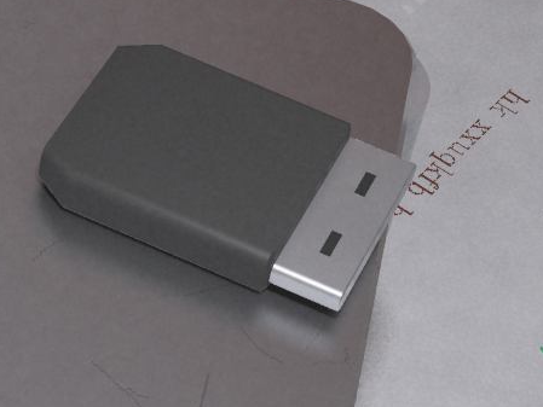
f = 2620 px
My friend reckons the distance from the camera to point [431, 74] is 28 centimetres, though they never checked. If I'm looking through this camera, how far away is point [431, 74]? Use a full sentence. Seen from the camera, point [431, 74] lies at a depth of 69.8 centimetres.
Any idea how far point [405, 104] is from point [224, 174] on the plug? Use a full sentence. Taking depth into account, point [224, 174] on the plug and point [405, 104] are 4.5 centimetres apart.
